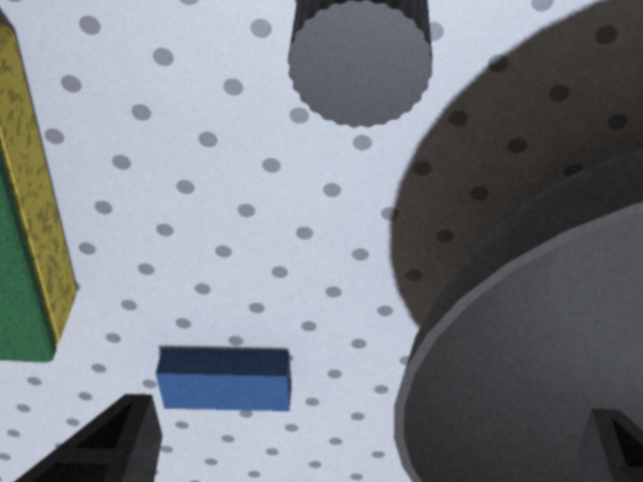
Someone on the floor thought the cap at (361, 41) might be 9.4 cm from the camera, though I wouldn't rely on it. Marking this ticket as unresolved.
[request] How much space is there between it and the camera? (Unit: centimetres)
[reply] Roughly 20.1 cm.
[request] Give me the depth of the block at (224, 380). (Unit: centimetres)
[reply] Roughly 32.4 cm.
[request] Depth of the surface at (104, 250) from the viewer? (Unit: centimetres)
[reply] Roughly 29.7 cm.
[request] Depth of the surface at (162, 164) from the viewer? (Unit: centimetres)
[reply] Roughly 27 cm.
